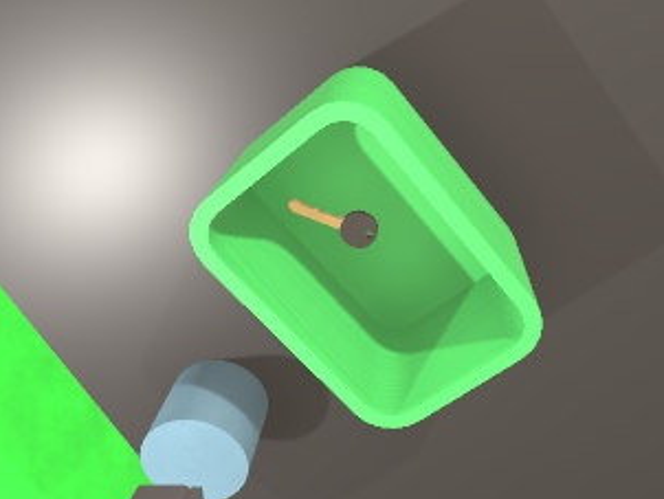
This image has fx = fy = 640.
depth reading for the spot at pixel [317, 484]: 41.8 centimetres
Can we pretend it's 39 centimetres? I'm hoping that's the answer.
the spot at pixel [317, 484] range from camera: 41.8 centimetres
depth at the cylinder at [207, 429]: 33.9 centimetres
